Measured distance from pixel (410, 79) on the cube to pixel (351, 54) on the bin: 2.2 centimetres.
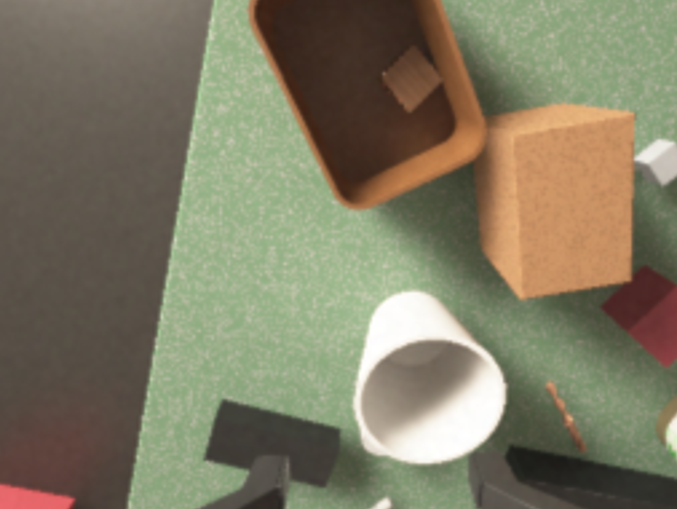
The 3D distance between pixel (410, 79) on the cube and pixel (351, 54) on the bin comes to 2.2 centimetres.
